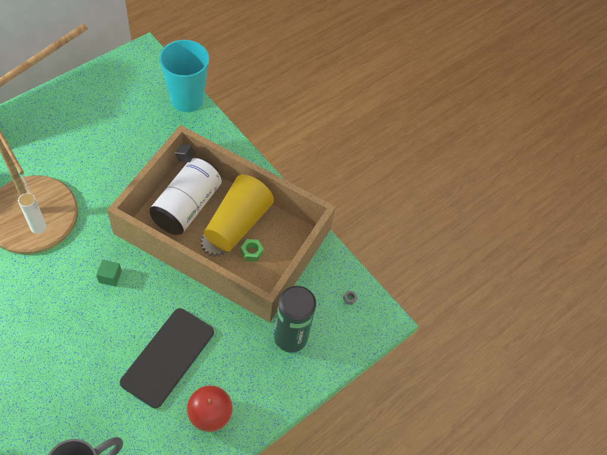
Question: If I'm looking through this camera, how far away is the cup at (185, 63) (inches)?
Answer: around 53.3 in

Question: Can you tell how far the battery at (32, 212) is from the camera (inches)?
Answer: around 38.2 in

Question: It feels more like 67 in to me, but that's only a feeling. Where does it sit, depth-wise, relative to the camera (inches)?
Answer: around 38.2 in

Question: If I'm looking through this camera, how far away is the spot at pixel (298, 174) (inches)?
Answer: around 89.8 in

